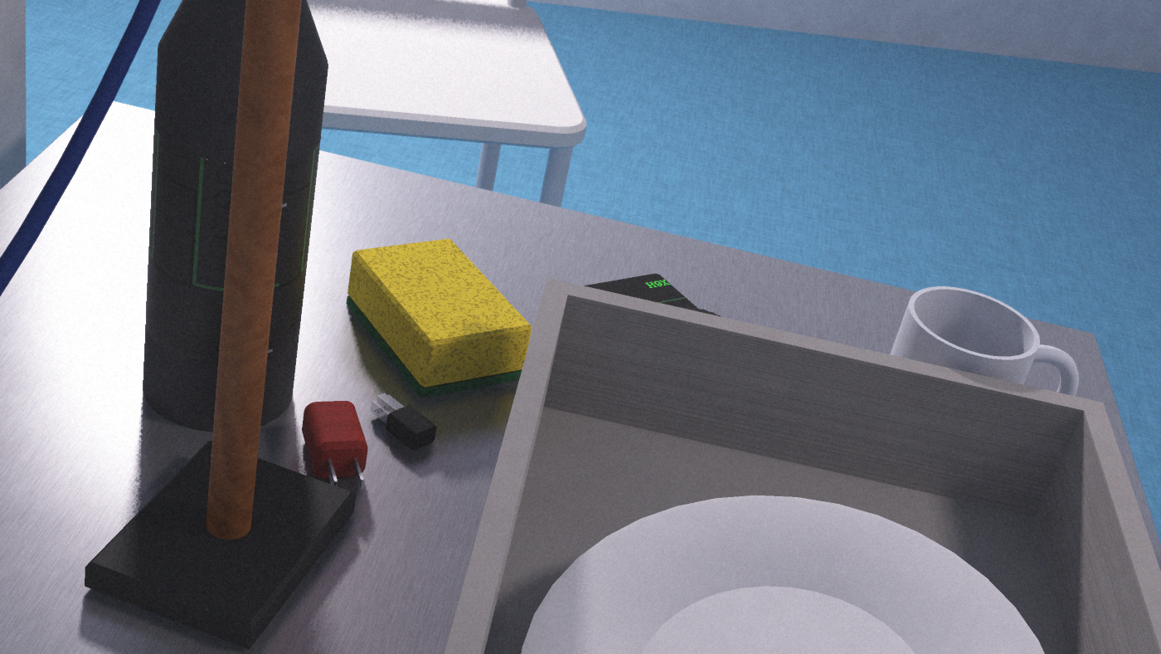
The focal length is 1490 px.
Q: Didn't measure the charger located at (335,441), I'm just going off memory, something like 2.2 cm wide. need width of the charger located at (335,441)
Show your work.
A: Depth ≈ 72.2 cm
Edges: (309, 453), (364, 438)
Apparent span = √((364 - 309)² + (453 - 438)²) = 57 px
True span = depth · apparent span / focal length = 72.2 · 57 / 1490 = 2.8 cm
